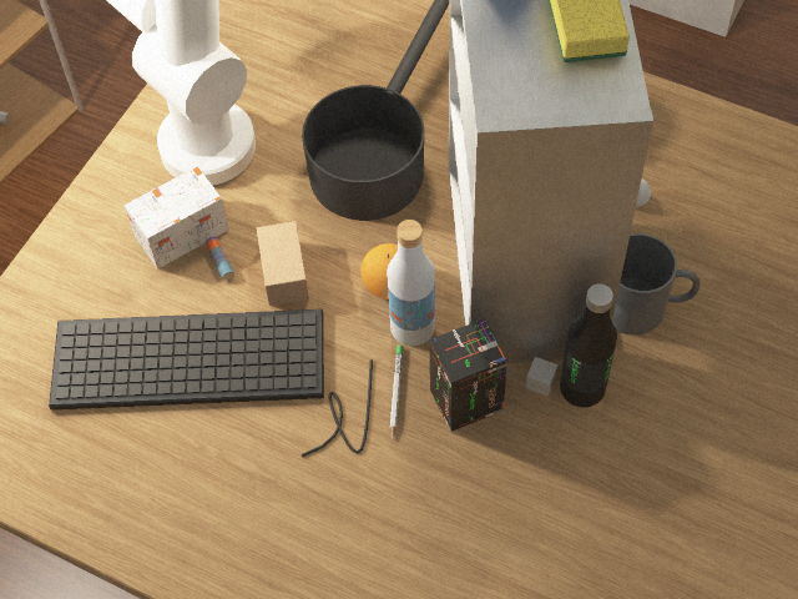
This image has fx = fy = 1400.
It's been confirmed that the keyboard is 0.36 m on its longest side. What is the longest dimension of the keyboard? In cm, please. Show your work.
True size = 36.0 cm (given)
There's nothing to calculate: the length is 36.0 cm.
